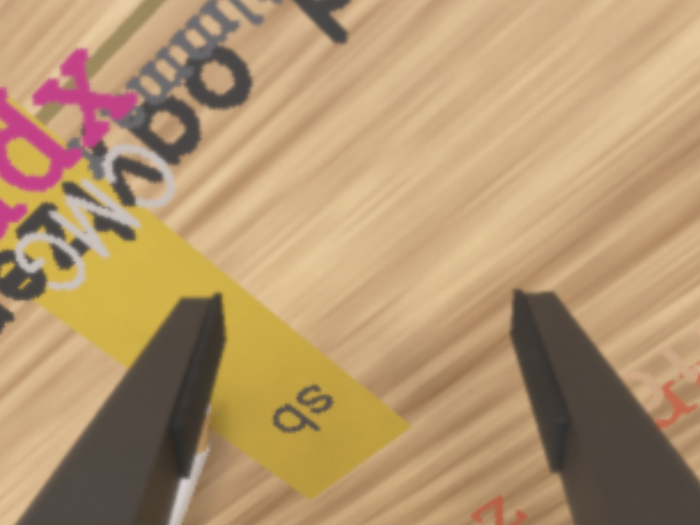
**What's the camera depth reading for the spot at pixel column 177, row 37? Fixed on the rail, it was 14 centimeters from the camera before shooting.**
14 centimeters

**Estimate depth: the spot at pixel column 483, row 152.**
15.3 centimeters

